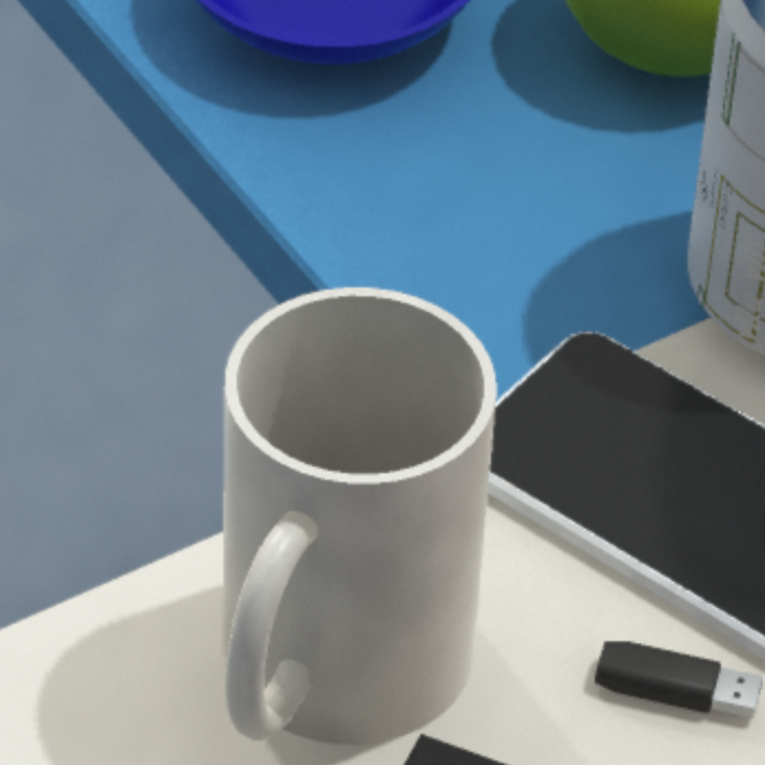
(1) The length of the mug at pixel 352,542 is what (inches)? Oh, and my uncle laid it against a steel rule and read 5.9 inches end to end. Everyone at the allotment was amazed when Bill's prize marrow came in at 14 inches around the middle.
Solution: 5.9 inches.
